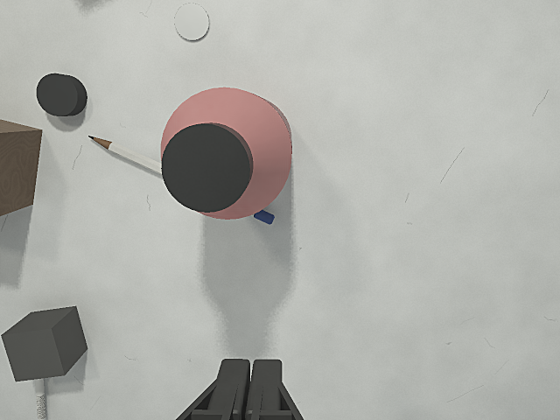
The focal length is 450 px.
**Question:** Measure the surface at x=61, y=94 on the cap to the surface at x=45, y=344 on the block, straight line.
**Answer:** 0.165 metres

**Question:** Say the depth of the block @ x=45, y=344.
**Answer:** 0.299 metres

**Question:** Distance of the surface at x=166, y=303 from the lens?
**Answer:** 0.328 metres

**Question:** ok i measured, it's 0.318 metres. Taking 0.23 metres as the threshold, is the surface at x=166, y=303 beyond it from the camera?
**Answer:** yep

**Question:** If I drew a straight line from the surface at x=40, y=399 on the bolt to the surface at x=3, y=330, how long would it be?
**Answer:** 0.058 metres

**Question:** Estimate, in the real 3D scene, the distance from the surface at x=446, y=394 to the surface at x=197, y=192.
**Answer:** 0.274 metres

